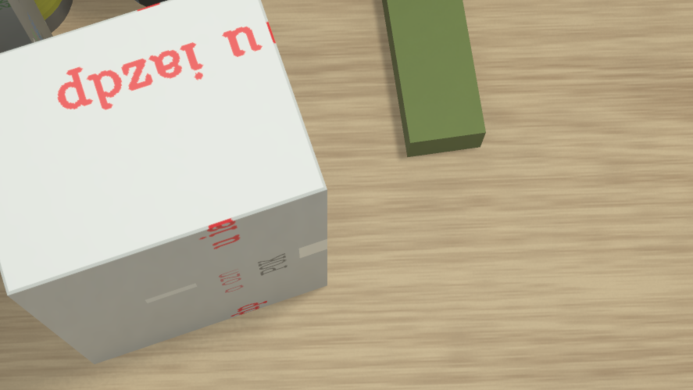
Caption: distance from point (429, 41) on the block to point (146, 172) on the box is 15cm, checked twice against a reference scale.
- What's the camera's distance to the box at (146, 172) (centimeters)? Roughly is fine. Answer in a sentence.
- That's 34cm.
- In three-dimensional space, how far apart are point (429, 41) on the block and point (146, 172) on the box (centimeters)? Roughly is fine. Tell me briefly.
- Straight line: 15cm.
